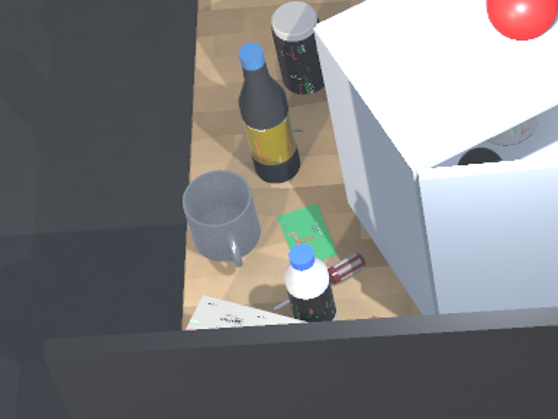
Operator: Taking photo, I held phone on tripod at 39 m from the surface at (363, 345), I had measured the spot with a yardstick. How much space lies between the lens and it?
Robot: That 39 m doesn't fit this picture. I'd estimate 2.03 m.
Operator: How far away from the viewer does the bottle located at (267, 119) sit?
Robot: ~2.75 m
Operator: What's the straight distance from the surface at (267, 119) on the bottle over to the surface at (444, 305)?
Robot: ~0.34 m
